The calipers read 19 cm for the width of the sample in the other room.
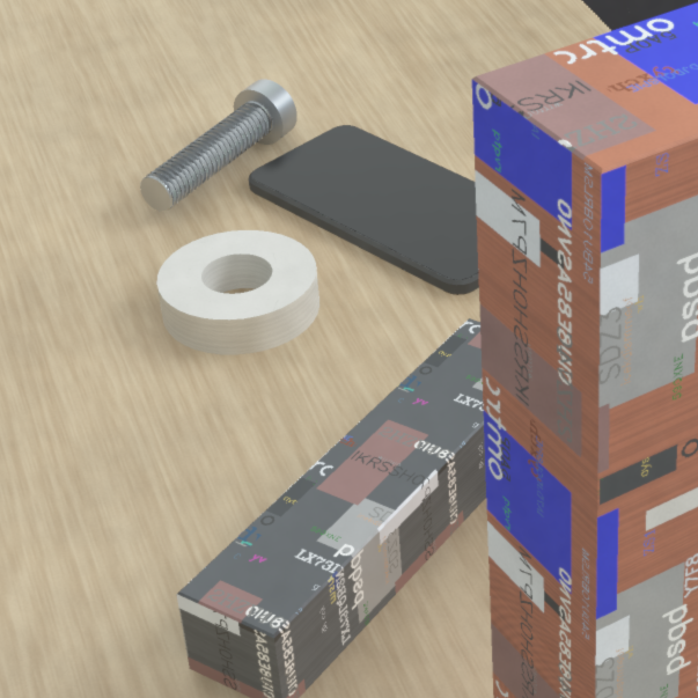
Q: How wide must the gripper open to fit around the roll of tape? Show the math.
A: Distance ≈ 84.0 cm
Endpoints: (159, 303), (318, 281)
Apparent span = √((318 − 159)² + (303 − 281)²) = 161 px
Focal length ≈ 1890 px
True span = distance × apparent span / focal length = 84.0 × 161 / 1890 = 7.2 cm
